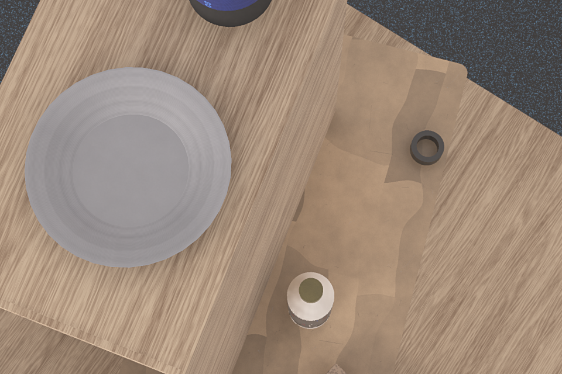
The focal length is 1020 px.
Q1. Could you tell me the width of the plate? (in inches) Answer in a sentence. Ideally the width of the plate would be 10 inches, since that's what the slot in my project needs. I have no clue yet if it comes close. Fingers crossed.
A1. I'd say 7.6 inches.

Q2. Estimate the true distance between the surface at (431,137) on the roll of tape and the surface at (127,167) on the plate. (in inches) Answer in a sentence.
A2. They're about 24.4 inches apart.

